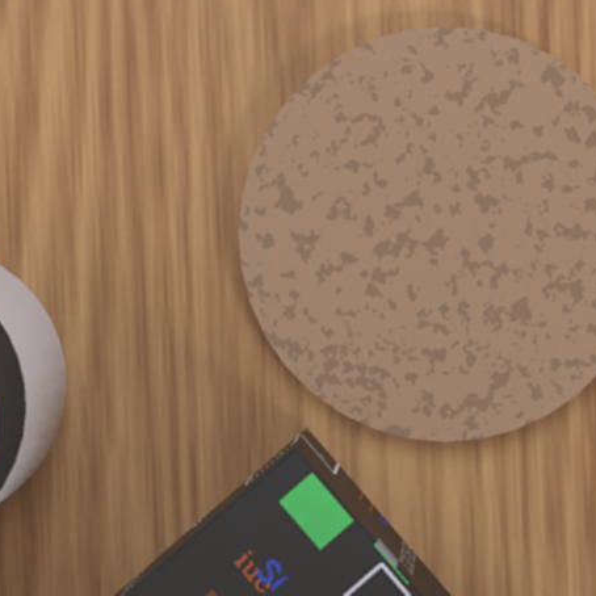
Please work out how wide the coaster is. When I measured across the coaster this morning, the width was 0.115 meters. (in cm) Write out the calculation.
Real span ~ 11.5 cm (given)
Answer: 11.5 cm
